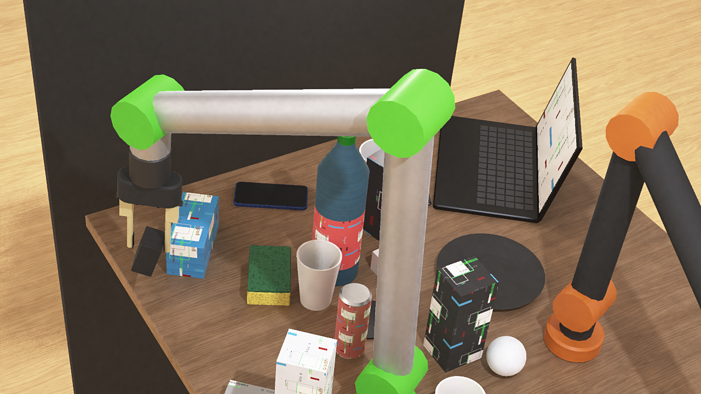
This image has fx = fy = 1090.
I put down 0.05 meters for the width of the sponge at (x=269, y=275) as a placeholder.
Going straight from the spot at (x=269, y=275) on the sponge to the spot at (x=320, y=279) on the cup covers 0.11 meters.
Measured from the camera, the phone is 2.11 meters away.
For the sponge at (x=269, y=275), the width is 0.07 meters.
